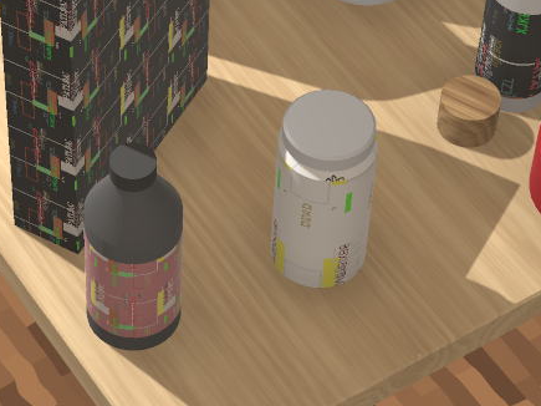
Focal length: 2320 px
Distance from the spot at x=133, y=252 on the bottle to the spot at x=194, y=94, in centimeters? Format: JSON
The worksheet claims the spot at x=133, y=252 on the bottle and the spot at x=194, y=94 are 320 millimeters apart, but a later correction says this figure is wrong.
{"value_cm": 25}
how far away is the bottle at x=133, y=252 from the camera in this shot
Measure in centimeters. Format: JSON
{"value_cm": 148}
